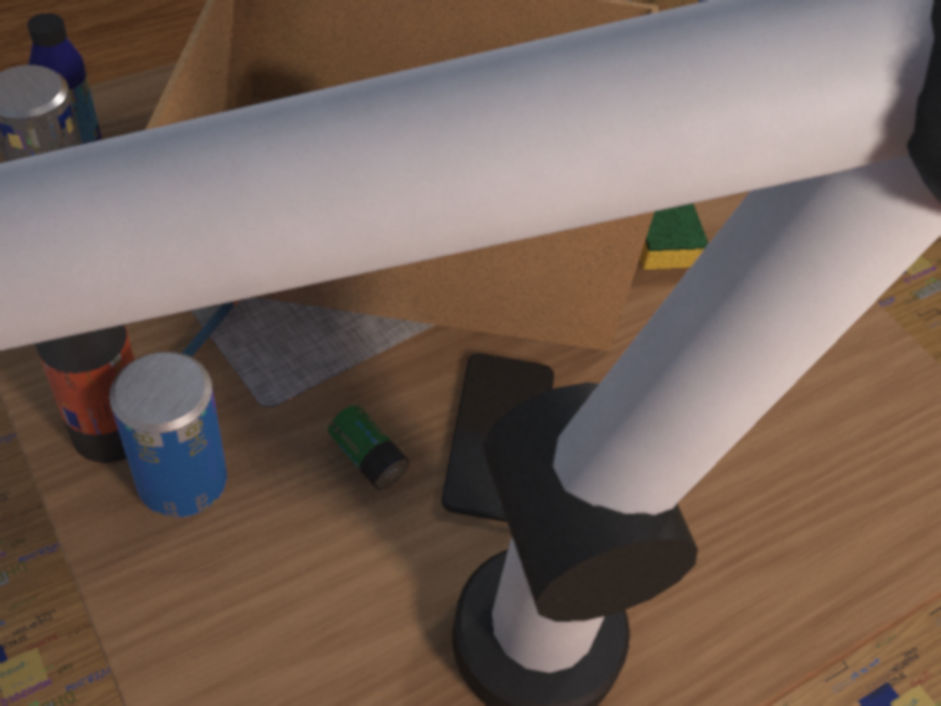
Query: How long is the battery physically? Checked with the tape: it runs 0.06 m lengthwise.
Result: 0.06 m
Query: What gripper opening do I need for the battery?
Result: 0.029 m
